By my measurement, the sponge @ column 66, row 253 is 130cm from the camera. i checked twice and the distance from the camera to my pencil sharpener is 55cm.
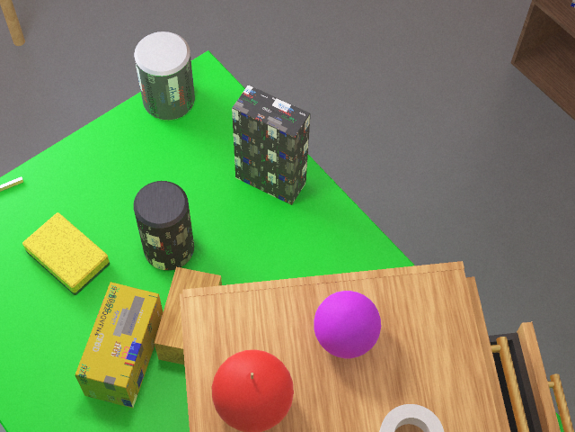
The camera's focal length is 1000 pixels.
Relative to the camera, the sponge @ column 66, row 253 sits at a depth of 130cm.
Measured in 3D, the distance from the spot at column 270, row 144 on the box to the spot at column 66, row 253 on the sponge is 30cm.
